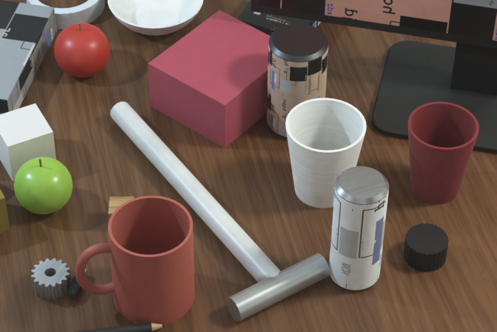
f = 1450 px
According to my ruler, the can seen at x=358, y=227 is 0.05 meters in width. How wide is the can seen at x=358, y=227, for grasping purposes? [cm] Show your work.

Real span ≈ 5.0 cm, as given
No estimate is needed, so the answer is 5.0 cm.
